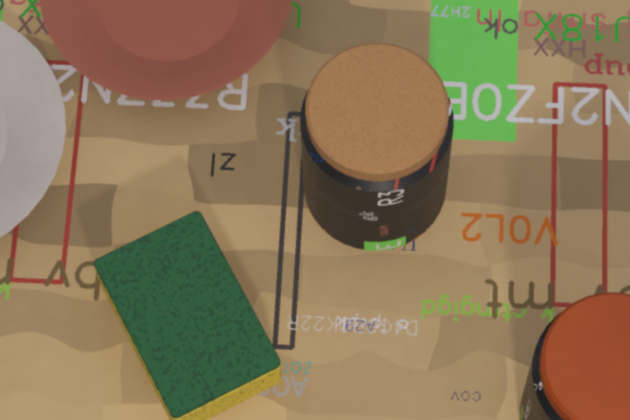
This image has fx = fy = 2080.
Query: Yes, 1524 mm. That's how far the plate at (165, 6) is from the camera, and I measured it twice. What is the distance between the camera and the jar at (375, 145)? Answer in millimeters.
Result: 1334
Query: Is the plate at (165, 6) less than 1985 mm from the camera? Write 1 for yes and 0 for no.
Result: 1
